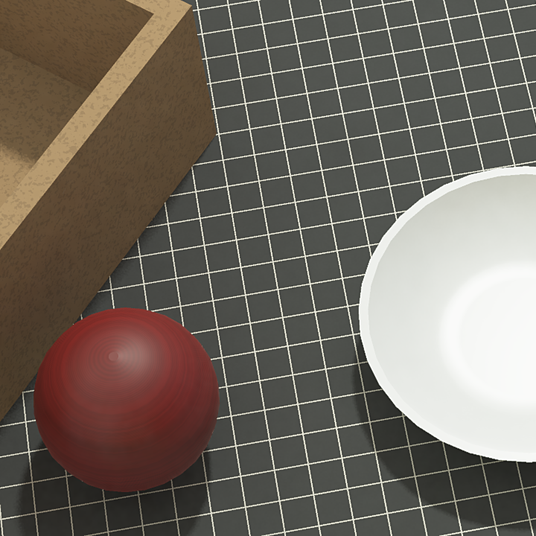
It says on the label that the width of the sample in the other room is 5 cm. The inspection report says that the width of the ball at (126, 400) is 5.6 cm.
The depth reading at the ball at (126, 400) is 68.6 cm.
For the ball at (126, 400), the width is 5.6 cm.
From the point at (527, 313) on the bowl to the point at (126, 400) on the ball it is 14.3 cm.
